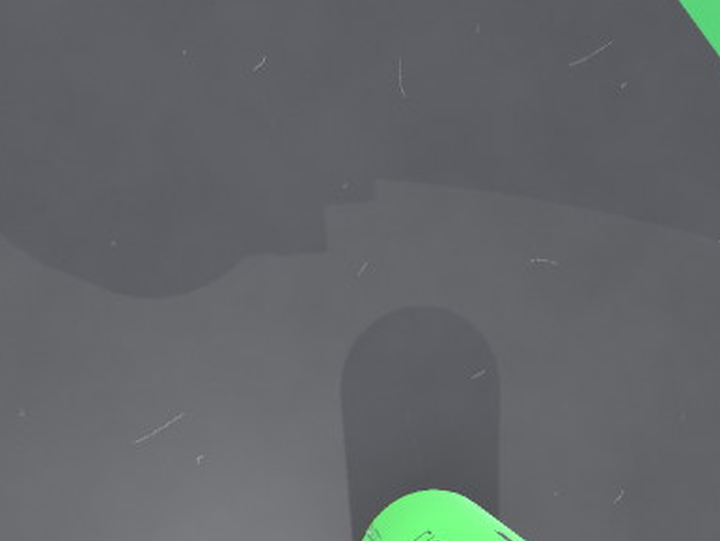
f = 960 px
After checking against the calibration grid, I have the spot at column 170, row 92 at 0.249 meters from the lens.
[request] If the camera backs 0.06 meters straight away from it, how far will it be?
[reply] That comes to 0.309 meters.
